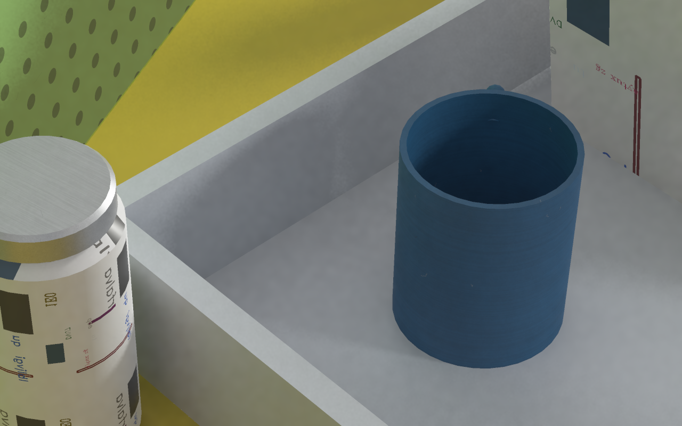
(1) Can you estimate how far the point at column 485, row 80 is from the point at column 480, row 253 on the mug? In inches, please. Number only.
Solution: 7.7
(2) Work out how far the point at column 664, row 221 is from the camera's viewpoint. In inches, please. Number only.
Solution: 37.8
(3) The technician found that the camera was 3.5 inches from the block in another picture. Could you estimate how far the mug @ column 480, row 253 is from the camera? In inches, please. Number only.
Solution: 32.9
